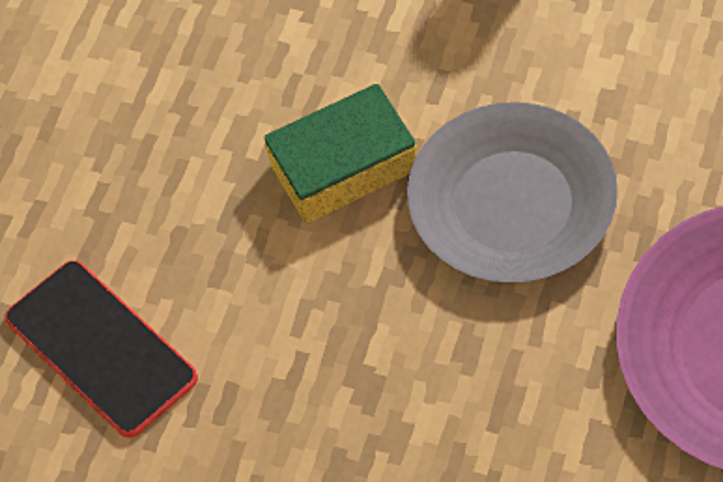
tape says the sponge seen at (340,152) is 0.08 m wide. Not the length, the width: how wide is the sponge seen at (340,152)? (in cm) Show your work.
Physical size: about 8.0 cm (given)
There's nothing to calculate: the width is 8.0 cm.
